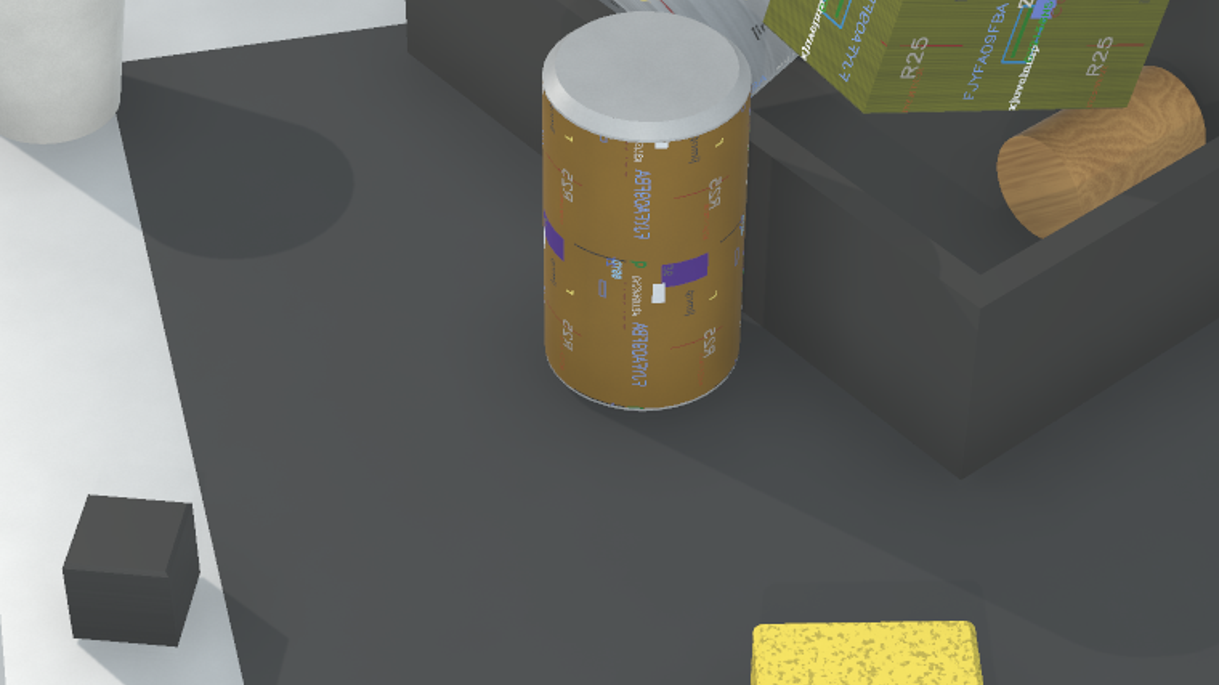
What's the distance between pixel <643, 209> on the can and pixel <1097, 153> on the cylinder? Approximately 0.193 metres
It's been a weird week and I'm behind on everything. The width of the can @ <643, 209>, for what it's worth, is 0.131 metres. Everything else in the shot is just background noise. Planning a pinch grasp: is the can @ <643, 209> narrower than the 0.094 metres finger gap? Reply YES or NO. NO
